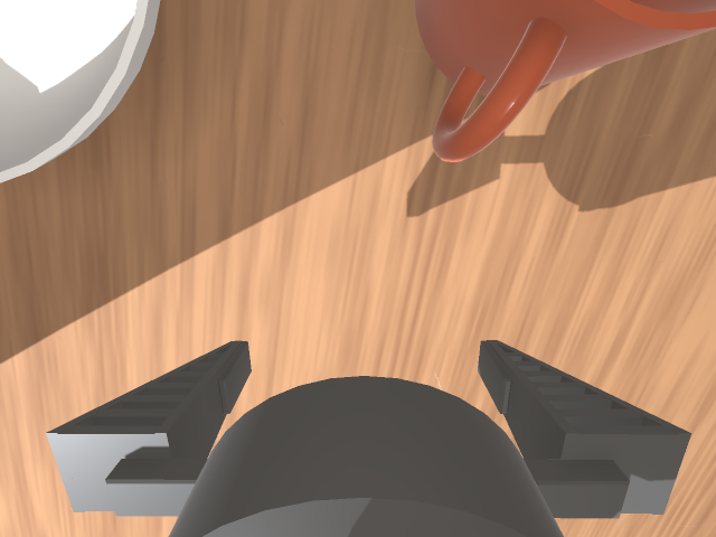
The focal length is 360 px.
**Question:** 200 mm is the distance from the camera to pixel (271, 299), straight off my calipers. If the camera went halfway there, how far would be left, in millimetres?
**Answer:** 100 mm.

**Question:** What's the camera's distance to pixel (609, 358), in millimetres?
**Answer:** Roughly 217 mm.

